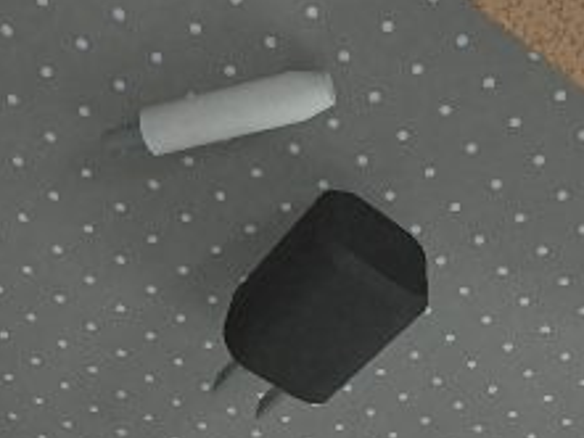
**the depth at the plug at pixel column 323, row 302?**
16.9 cm

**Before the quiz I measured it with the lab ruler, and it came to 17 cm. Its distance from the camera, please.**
17 cm

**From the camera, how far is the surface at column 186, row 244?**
20.3 cm

